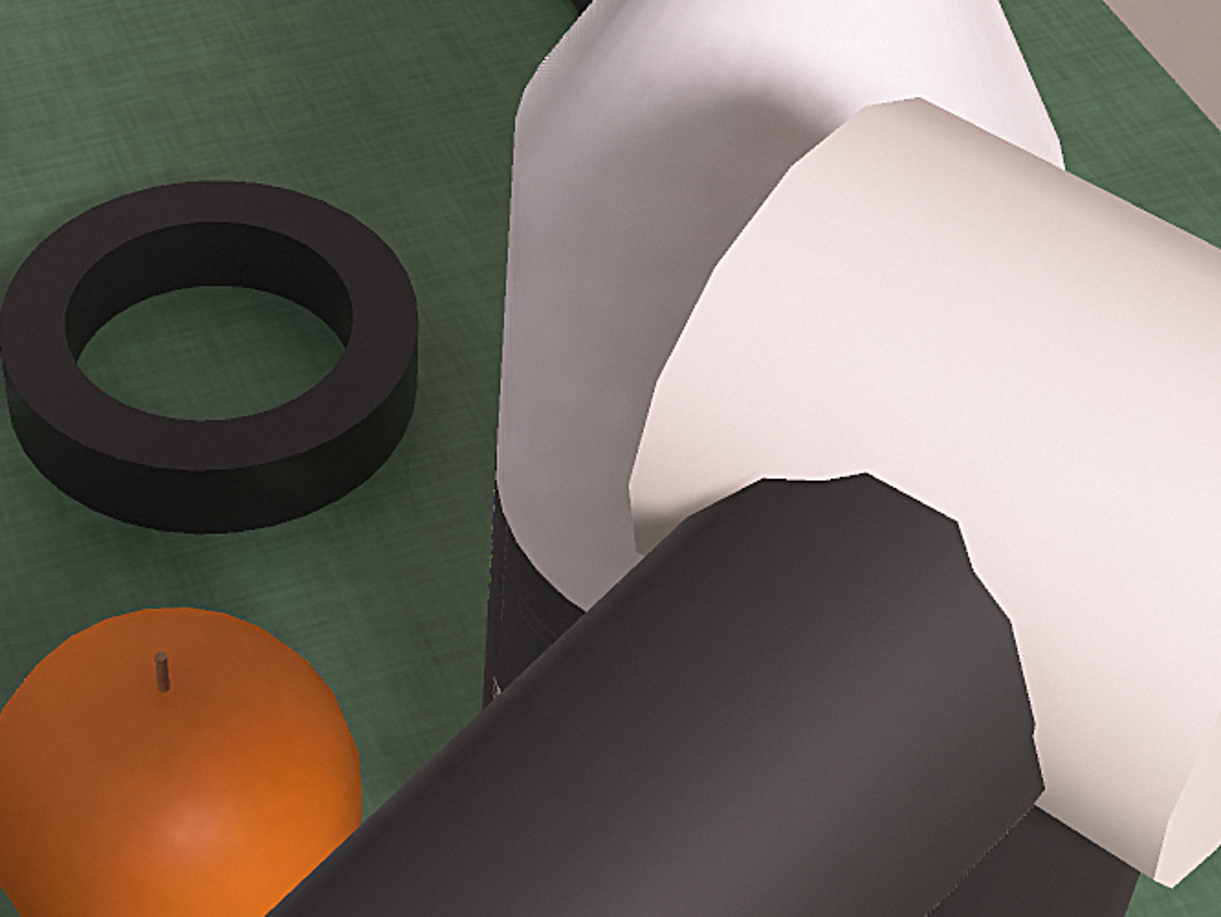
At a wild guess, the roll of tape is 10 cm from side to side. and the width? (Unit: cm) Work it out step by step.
Distance from the camera ~ 68.3 cm
Edges: (2, 356), (417, 356)
Span in the image = 417 - 2 = 415 px
Focal length ~ 2630 px
True span = distance from the camera * span in the image / focal length = 68.3 * 415 / 2630 = 10.8 cm
